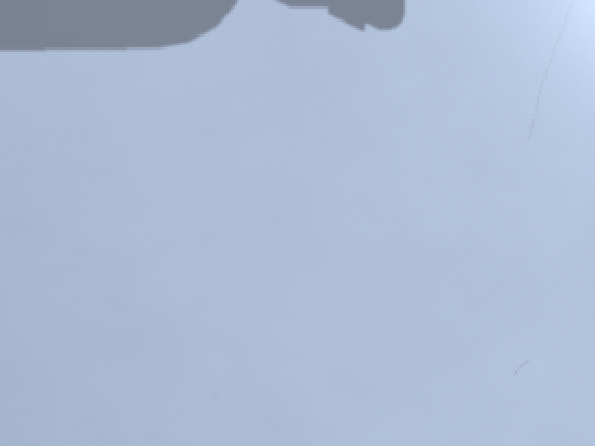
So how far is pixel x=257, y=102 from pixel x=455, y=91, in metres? around 0.054 m
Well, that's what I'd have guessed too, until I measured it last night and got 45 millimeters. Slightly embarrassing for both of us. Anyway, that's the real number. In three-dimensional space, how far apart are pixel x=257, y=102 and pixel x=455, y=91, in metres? 0.045 m
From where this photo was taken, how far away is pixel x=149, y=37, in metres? around 0.206 m
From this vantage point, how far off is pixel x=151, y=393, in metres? around 0.256 m
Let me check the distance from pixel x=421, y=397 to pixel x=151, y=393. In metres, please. around 0.074 m
